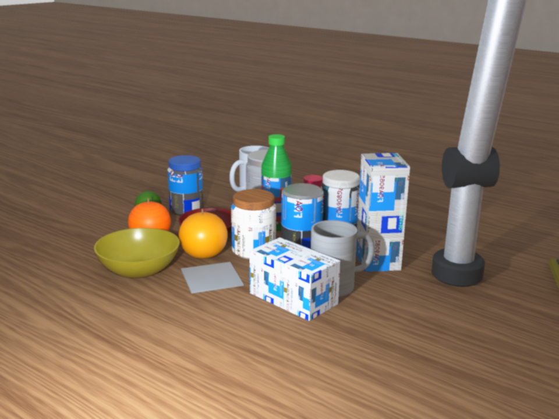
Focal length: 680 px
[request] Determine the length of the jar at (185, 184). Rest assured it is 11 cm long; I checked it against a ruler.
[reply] 11 cm.
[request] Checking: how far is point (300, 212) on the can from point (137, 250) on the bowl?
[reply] ~28.8 cm.
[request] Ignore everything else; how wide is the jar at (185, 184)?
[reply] ~6.6 cm.
